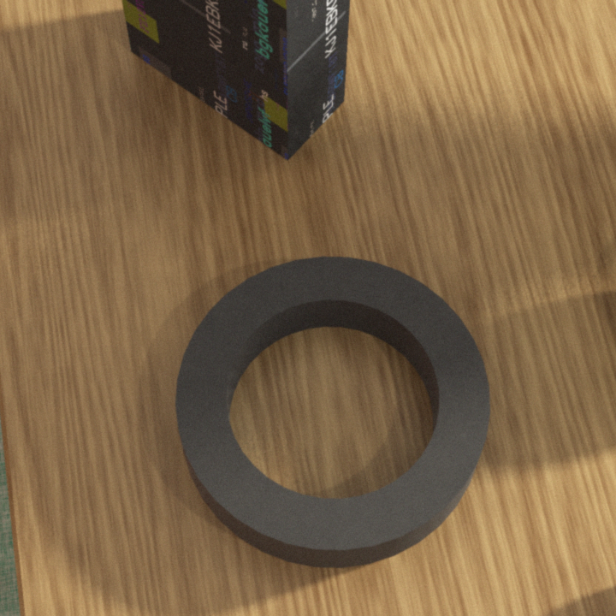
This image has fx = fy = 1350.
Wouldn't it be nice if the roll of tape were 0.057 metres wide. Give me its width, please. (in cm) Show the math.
Distance from the camera ≈ 48.0 cm
Edge pixels: (176, 412), (489, 412)
Span in pixels = 489 − 176 = 313 px
Actual span = distance from the camera × span in pixels / focal length = 48.0 × 313 / 1350 = 11.1 cm
